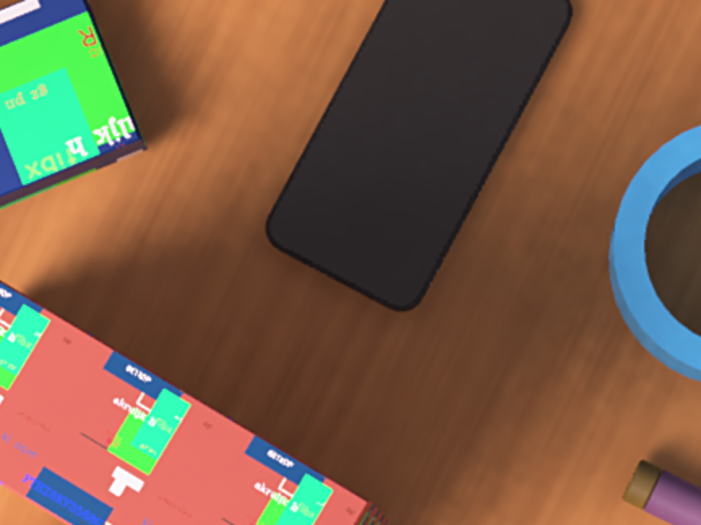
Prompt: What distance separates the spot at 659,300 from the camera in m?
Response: Approx. 1.28 m.

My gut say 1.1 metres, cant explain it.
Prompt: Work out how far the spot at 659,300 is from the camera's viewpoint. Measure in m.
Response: Approx. 1.28 m.

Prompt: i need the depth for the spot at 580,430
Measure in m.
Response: Approx. 1.32 m.

